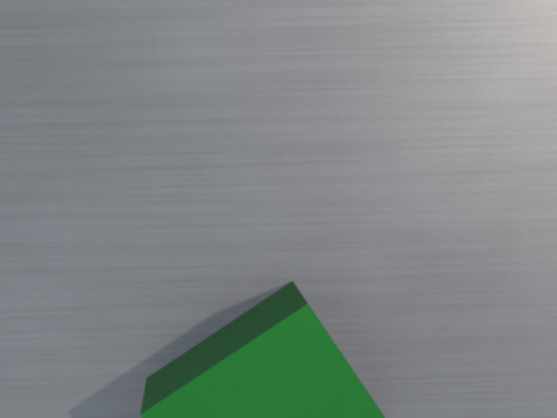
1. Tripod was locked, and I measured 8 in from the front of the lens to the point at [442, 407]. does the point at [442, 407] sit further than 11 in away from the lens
no
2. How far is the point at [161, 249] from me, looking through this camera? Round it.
7 in
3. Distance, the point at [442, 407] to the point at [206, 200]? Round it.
3 in
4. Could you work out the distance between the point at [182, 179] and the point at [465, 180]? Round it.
3 in
